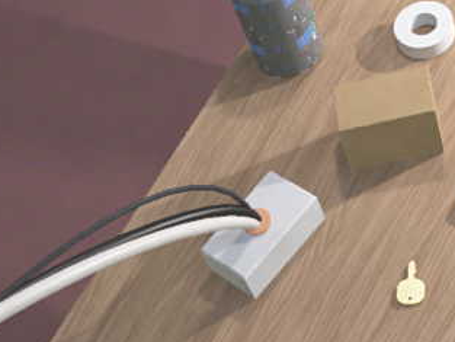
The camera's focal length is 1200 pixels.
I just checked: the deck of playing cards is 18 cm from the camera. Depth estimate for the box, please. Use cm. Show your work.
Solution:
Actual size ~ 9.9 cm
Edges: (337, 129), (435, 108)
Apparent size = sqrt((435 - 337)**2 + (129 - 108)**2) = 100 px
Distance = focal length * actual size / apparent size = 1200 * 9.9 / 100 = 118.8 cm
